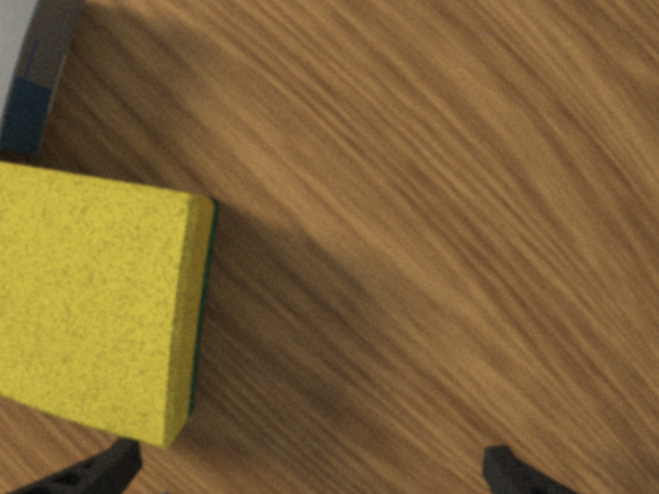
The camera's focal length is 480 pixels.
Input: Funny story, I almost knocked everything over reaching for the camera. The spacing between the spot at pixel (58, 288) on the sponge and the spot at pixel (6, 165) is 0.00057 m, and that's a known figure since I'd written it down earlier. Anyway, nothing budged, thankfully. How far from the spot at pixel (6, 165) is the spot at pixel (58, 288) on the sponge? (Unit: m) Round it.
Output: It looks closer to 0.04 m, so I'd double-check that 0.00057 m.
